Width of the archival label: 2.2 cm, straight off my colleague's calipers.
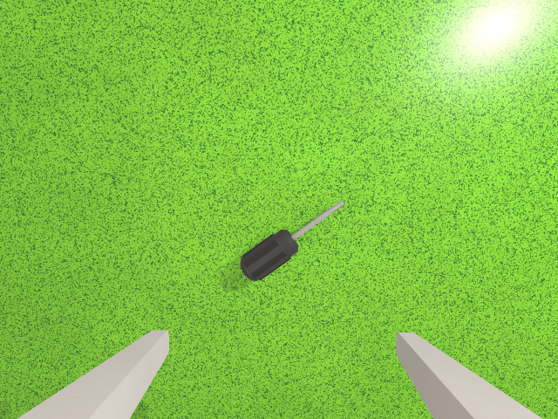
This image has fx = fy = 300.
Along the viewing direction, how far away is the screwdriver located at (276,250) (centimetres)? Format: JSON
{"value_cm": 21.3}

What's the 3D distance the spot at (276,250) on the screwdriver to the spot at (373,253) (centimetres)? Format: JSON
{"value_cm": 8}

